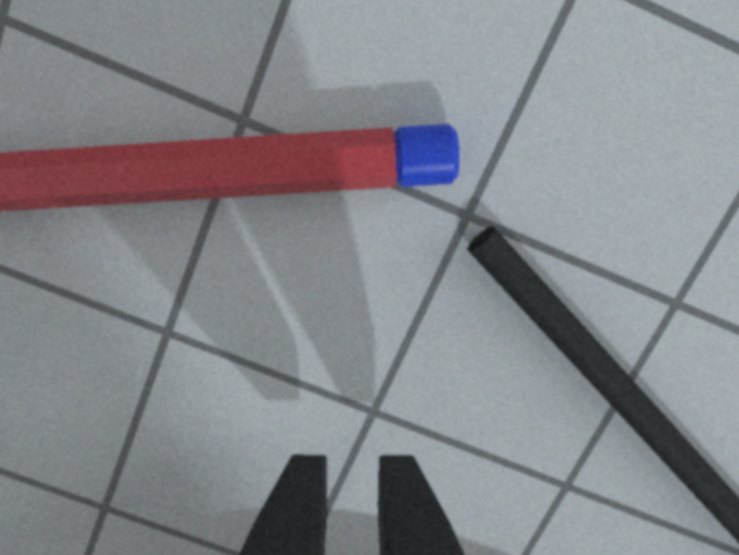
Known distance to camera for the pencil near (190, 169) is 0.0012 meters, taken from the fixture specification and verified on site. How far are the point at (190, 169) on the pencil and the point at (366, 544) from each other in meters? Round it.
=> 0.08 meters
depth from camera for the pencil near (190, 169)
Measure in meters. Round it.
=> That 0.0012 meters doesn't fit this picture. I'd estimate 0.09 meters.
